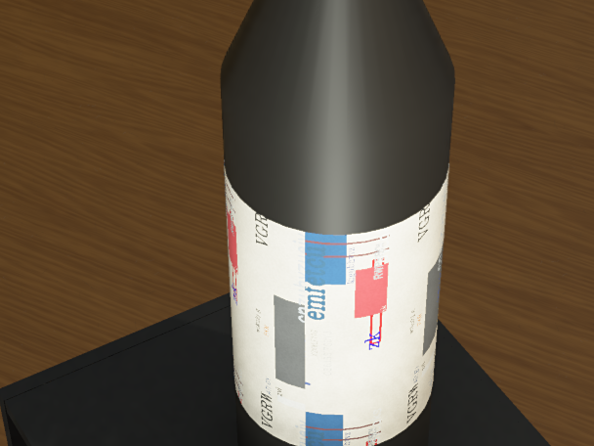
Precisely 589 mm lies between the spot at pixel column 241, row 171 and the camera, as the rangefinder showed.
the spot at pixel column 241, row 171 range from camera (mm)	589
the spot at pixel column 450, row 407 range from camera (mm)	741
